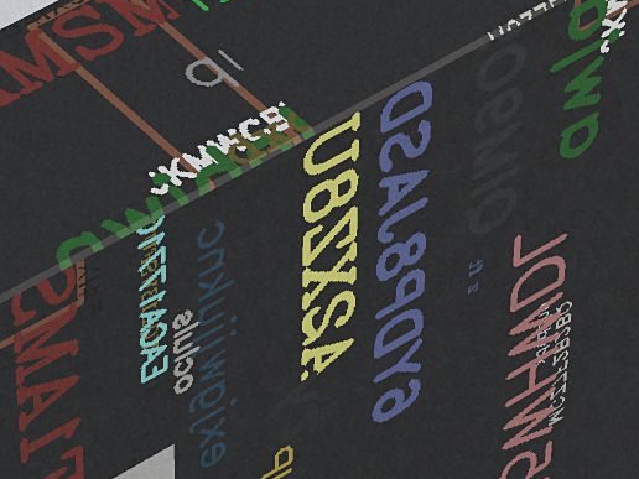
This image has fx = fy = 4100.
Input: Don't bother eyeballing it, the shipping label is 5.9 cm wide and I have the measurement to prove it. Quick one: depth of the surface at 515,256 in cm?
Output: 66.8
